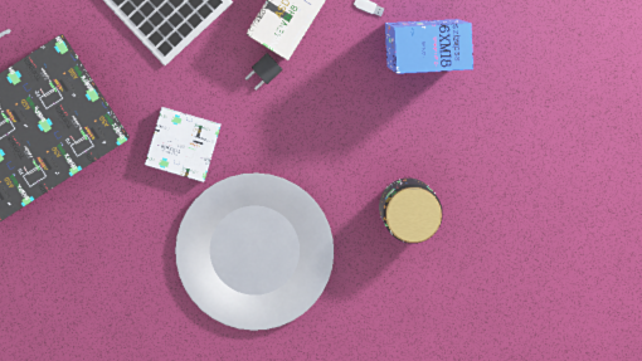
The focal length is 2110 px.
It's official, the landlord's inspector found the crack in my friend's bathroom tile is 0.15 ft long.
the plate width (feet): 0.7
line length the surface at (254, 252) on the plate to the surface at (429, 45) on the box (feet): 1.4
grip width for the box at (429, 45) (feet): 0.2
